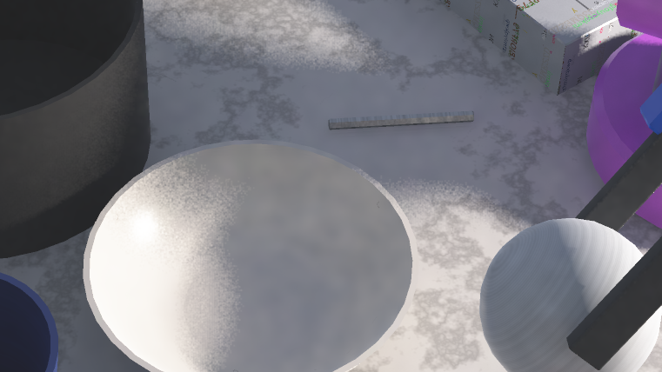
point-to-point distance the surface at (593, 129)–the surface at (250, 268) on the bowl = 19.4cm
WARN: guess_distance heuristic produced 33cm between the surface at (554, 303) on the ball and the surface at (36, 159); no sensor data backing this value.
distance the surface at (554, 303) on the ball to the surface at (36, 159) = 33.5cm
